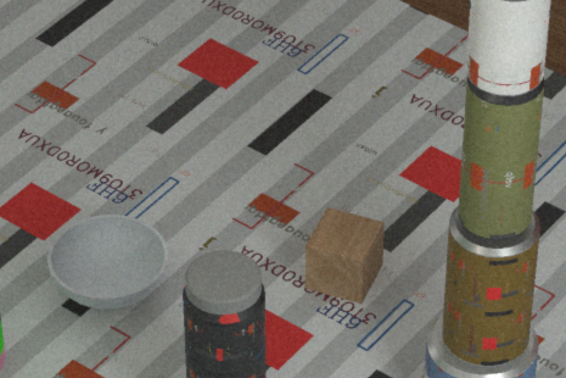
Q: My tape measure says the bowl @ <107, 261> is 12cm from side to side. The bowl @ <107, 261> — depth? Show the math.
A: True span = 12.0 cm, as given
Endpoints: (48, 261), (167, 261)
Span in the image = 167 − 48 = 119 px
Focal length ≈ 2390 px
Depth = focal length × true span ÷ span in the image = 2390 × 12.0 ÷ 119 = 241.0 cm
